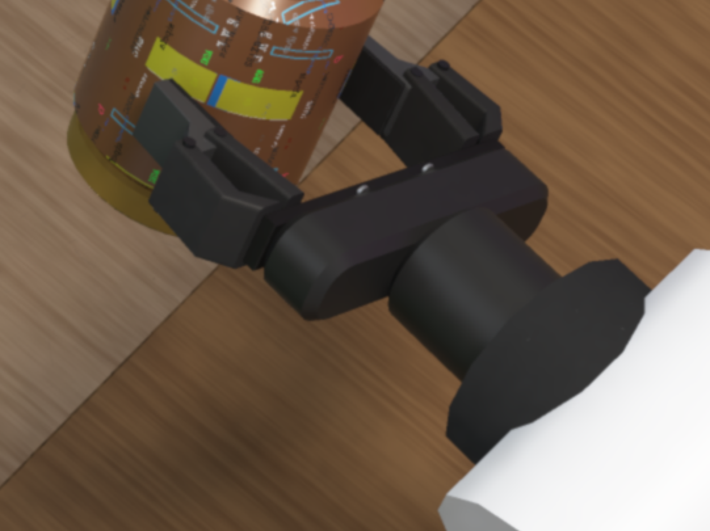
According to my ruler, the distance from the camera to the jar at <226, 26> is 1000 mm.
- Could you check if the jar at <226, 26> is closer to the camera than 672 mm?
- no
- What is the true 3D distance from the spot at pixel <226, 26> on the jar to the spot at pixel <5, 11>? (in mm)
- 968 mm
